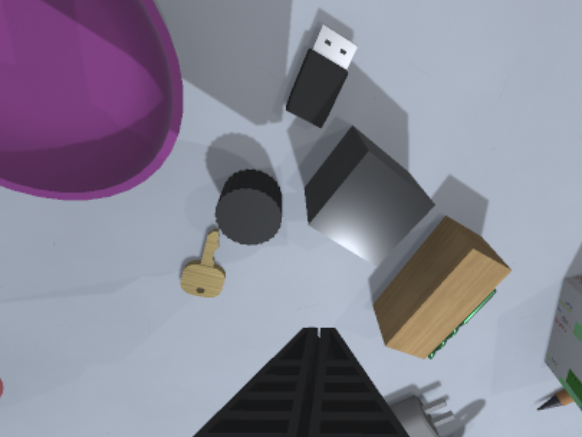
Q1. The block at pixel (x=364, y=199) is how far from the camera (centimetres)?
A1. 12.7 cm

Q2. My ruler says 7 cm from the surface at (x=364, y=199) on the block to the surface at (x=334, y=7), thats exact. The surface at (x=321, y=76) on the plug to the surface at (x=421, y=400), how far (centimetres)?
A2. 24.6 cm

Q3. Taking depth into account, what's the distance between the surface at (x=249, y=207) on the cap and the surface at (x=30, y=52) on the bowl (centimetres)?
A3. 8.5 cm

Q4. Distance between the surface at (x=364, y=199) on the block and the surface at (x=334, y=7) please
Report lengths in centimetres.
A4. 7 cm

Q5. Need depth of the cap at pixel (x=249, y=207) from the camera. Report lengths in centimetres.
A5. 14.8 cm

